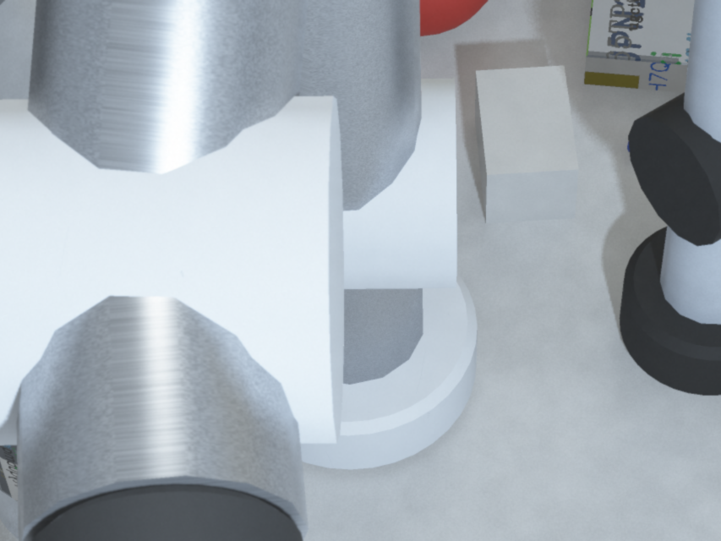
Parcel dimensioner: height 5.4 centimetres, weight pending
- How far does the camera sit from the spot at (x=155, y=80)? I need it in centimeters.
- It's 47.2 centimetres away.
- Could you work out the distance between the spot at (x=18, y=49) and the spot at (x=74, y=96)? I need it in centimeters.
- About 20.9 centimetres apart.
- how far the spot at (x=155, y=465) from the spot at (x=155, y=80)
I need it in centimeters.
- The distance is about 8.5 centimetres.
